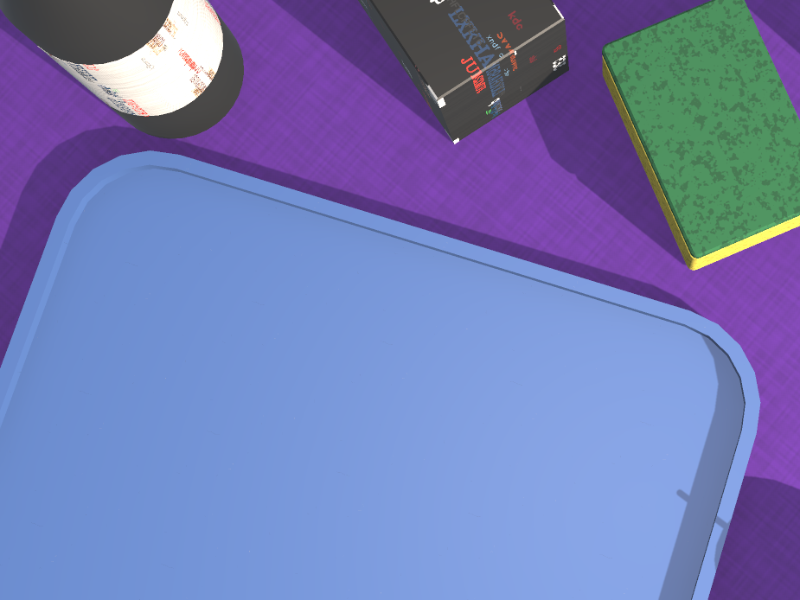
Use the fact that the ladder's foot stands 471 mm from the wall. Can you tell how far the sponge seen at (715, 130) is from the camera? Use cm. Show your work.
True size ≈ 10.0 cm
Opposite edges: (666, 18), (764, 239)
Size in the image = √((764 - 666)² + (239 - 18)²) = 242 px
Focal length ≈ 1640 px
Depth = focal length · true size / size in the image = 1640 · 10.0 / 242 = 67.8 cm
